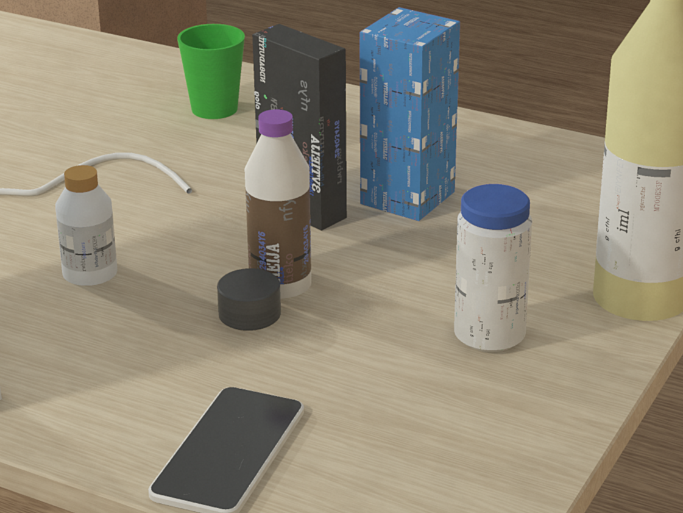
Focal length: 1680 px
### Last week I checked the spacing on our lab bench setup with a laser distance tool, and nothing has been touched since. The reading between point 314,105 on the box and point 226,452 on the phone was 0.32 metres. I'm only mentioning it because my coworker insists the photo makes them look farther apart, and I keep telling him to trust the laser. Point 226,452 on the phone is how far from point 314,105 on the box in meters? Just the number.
0.32

